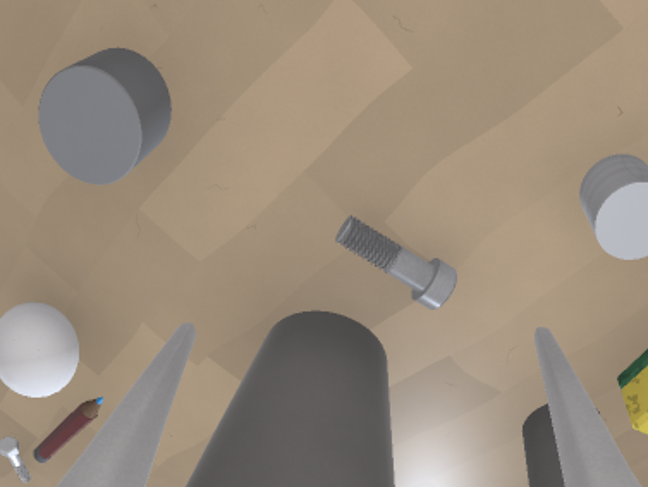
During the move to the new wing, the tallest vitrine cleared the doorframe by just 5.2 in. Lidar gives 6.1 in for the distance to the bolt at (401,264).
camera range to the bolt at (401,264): 6.1 in
